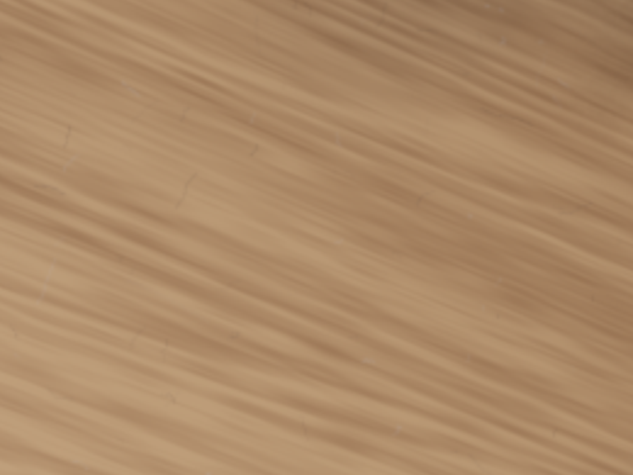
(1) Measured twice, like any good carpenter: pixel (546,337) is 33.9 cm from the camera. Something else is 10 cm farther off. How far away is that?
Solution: 43.9 cm.
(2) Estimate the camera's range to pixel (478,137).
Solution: Roughly 33.9 cm.
